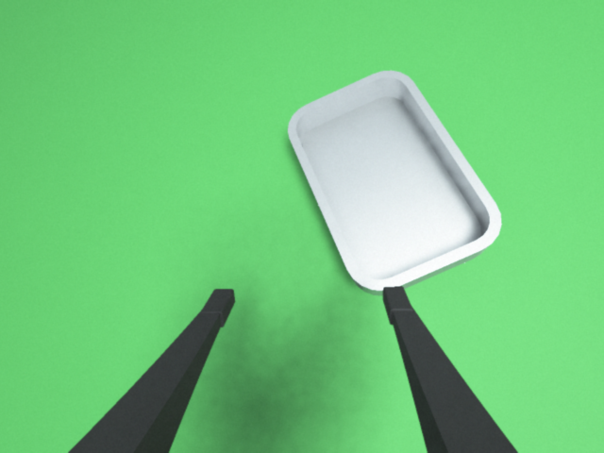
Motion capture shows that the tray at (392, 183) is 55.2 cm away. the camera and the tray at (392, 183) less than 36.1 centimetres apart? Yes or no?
no
